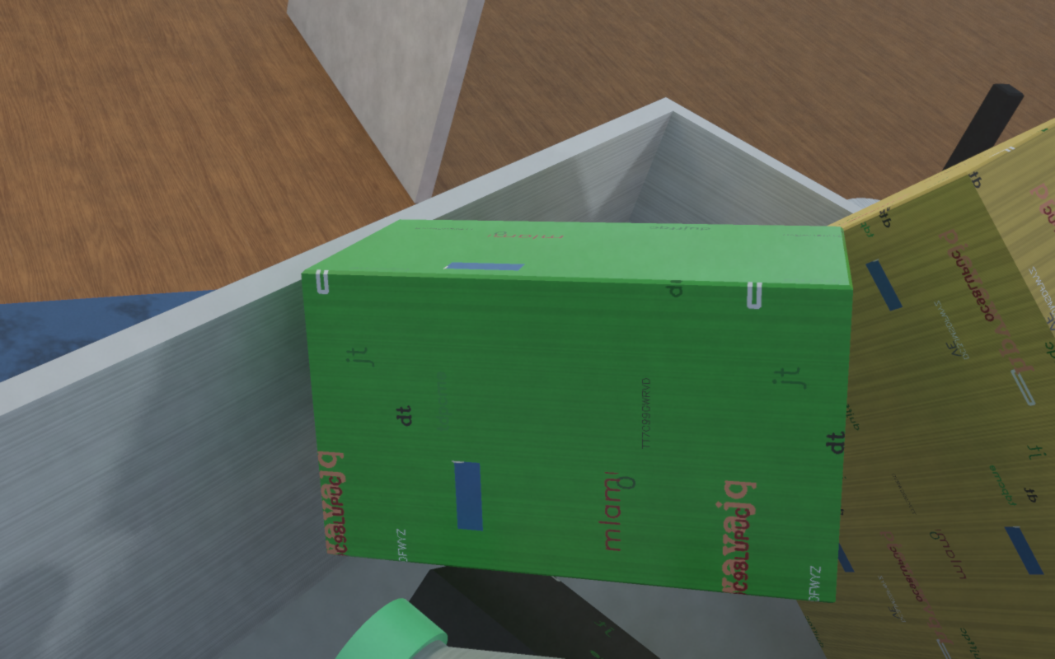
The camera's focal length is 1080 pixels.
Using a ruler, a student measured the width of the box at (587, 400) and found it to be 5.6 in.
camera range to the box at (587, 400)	11 in
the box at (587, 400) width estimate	5.6 in
